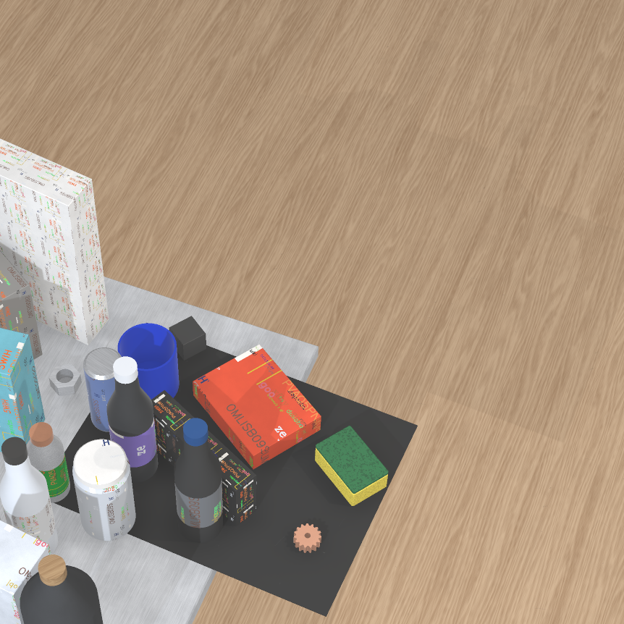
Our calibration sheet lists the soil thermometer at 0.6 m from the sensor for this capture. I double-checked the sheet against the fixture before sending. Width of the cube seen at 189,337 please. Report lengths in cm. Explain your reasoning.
Depth ≈ 220.5 cm
Edges: (176, 343), (203, 330)
Size in the image = √((203 - 176)² + (343 - 330)²) = 30 px
Focal length ≈ 1550 px
True size = depth · size in the image / focal length = 220.5 · 30 / 1550 = 4.3 cm
